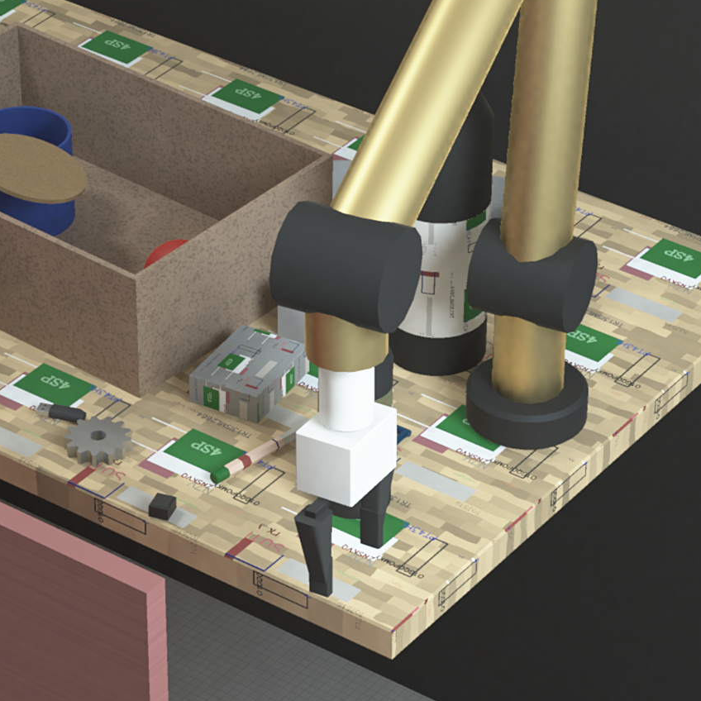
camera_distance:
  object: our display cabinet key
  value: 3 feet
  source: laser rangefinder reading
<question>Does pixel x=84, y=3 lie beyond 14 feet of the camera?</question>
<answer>No.</answer>
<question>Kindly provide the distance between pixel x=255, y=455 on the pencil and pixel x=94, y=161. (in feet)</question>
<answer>1.6</answer>
